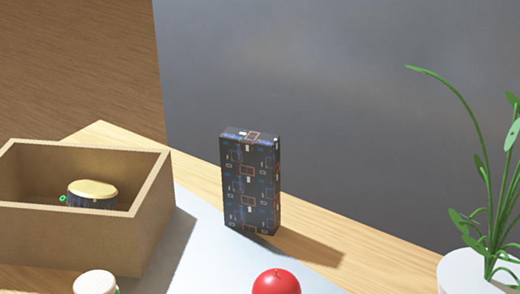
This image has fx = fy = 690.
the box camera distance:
1144mm
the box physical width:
100mm
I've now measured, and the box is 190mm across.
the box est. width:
190mm
